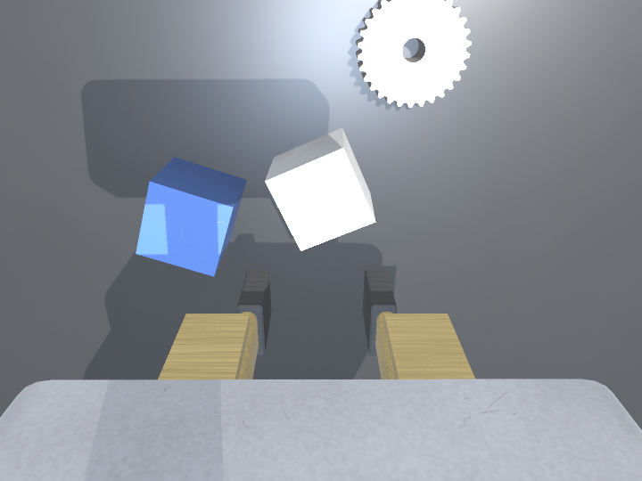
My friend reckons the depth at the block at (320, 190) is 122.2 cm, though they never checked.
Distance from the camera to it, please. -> It's roughly 16.7 cm from the lens.
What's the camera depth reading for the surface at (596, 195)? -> The surface at (596, 195) sits about 19.6 cm away.
